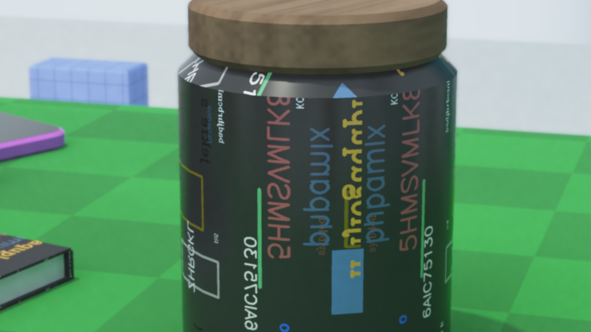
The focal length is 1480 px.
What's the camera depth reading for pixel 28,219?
55.6 centimeters

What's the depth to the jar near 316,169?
37.4 centimeters

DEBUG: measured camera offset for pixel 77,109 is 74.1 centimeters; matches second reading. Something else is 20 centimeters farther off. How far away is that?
94.1 centimeters

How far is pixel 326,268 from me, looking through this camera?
38.1 centimeters

